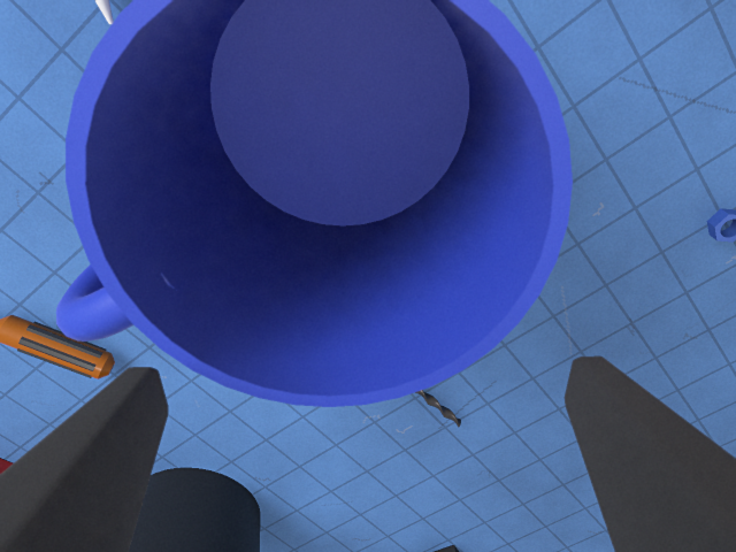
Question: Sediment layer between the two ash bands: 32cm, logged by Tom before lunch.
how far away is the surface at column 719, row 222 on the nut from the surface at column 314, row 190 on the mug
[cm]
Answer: About 13cm

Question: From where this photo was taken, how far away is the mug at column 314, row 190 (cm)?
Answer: About 17cm

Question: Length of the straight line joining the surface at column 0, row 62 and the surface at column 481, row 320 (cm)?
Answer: About 15cm

